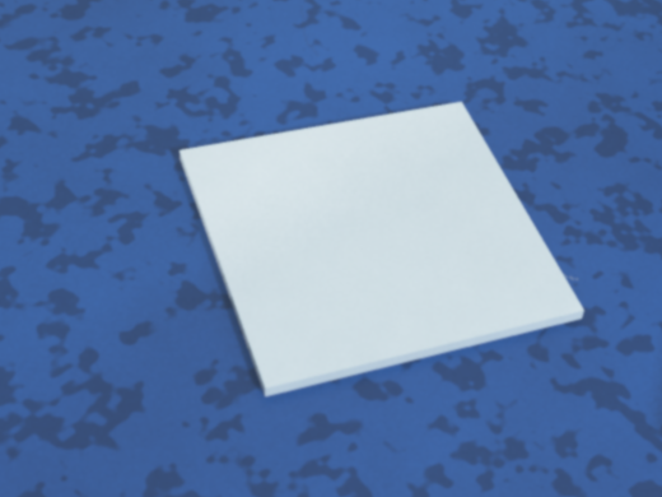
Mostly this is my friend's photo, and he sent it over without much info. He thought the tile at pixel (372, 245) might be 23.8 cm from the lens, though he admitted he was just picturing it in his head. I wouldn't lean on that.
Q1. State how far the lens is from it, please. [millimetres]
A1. 214

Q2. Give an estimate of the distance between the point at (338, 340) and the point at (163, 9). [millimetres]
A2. 96

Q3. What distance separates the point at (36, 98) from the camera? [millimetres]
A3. 239

